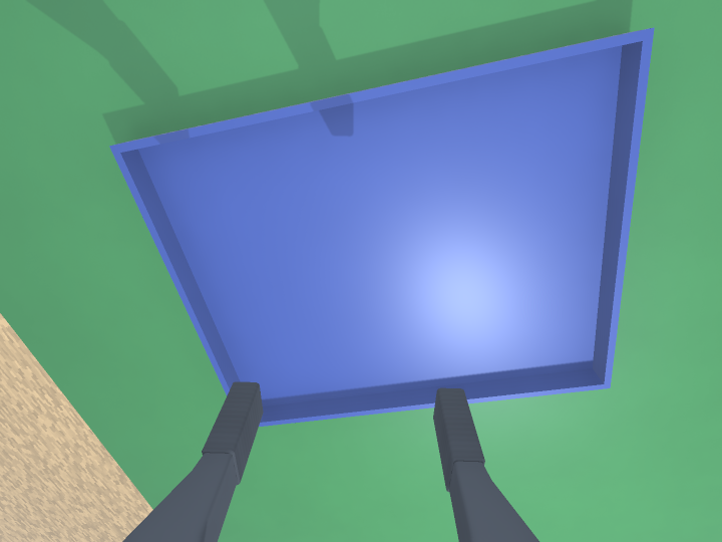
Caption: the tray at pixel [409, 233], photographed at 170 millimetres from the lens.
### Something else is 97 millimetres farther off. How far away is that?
267 millimetres

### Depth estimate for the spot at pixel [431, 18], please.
136 millimetres

